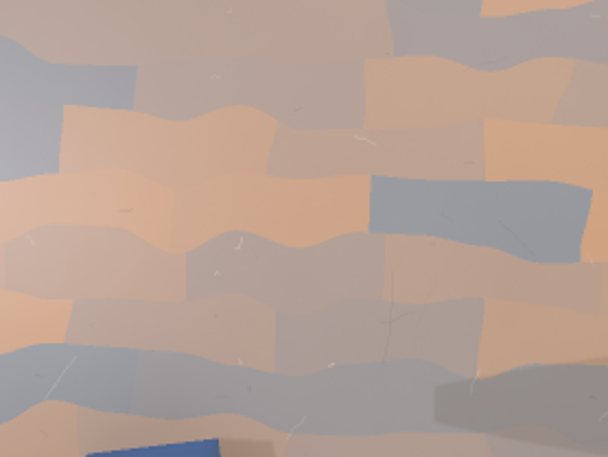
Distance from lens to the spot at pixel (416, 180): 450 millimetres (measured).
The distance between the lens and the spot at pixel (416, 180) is 450 millimetres.
